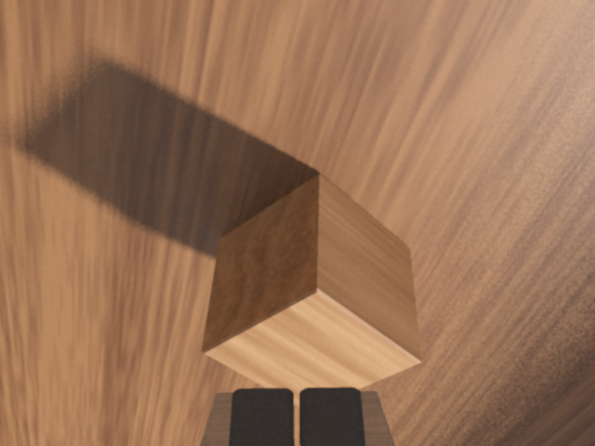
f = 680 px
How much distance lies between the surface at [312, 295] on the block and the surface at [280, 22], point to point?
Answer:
0.069m
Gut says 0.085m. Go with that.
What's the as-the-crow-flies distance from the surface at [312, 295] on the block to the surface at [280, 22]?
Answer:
0.069m
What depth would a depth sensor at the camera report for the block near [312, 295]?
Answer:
0.173m
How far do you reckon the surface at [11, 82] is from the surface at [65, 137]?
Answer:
0.021m
